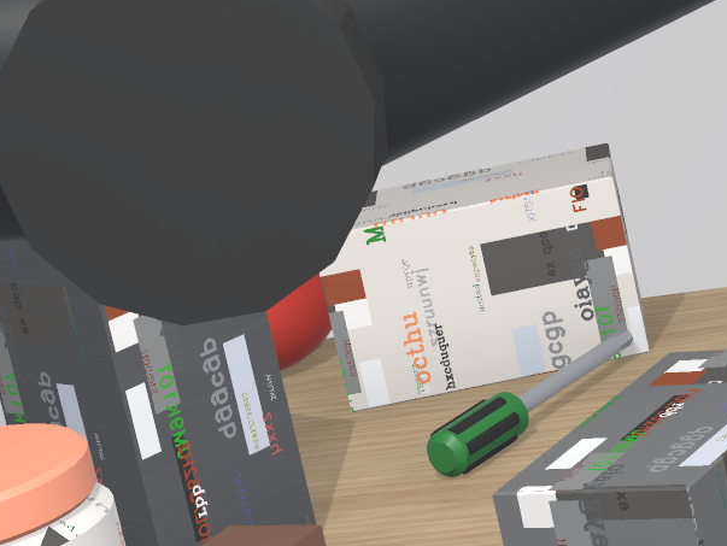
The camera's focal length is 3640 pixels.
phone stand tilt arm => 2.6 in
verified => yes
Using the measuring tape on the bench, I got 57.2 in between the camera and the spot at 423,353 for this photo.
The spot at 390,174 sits 161.4 in from the camera.
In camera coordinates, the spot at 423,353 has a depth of 57.2 in.
